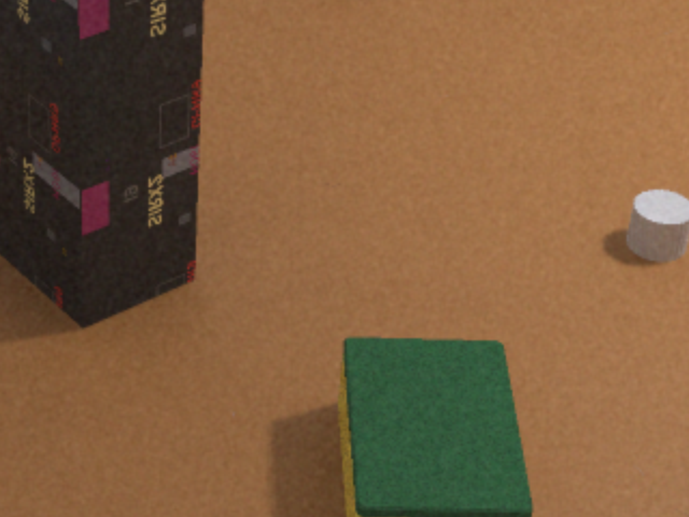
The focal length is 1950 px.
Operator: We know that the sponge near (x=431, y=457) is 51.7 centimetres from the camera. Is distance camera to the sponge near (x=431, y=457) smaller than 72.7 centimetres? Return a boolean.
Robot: True
